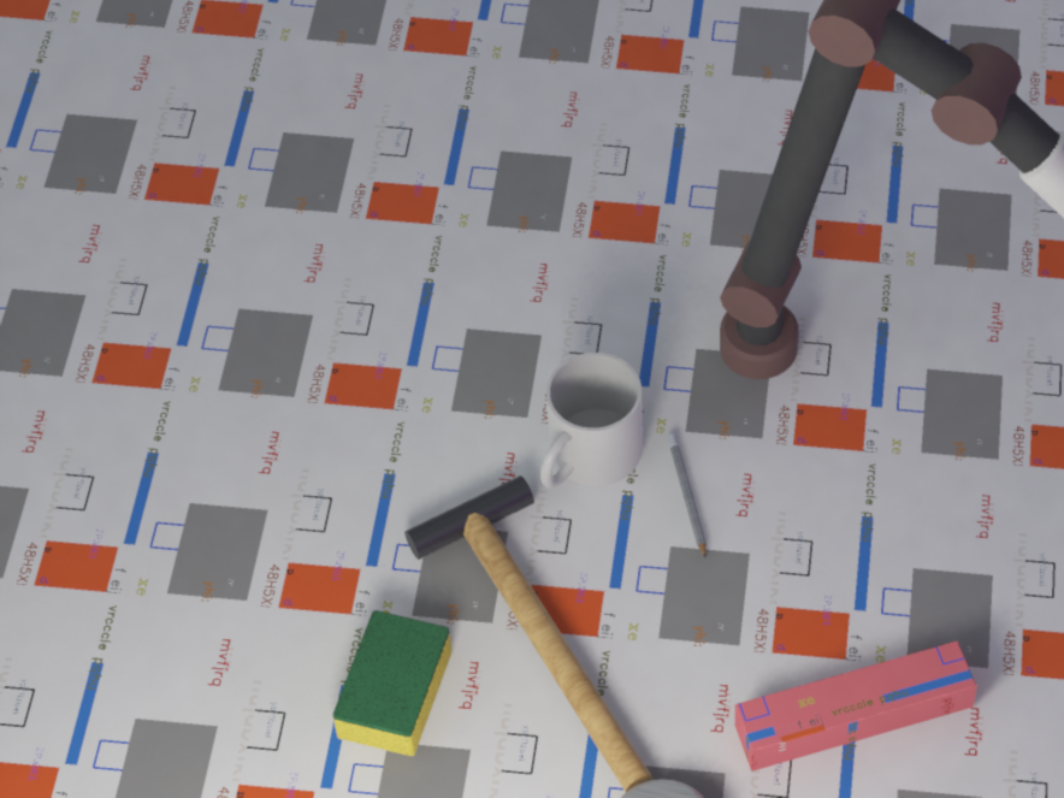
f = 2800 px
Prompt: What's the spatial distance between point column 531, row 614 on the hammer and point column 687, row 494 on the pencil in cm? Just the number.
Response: 18

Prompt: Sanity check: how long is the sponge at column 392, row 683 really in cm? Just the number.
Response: 11

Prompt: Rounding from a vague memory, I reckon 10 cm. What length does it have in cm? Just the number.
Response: 11

